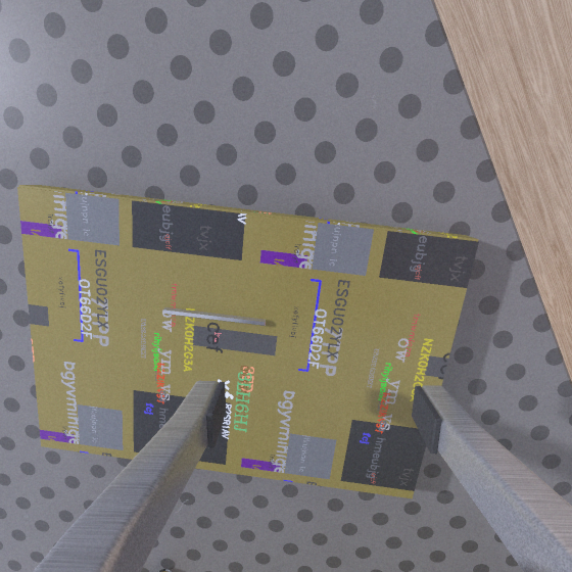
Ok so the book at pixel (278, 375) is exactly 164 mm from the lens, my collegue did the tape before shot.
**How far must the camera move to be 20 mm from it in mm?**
144 mm

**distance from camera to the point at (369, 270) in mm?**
148 mm

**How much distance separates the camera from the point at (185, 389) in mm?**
169 mm

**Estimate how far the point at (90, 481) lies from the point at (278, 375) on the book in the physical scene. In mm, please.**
136 mm

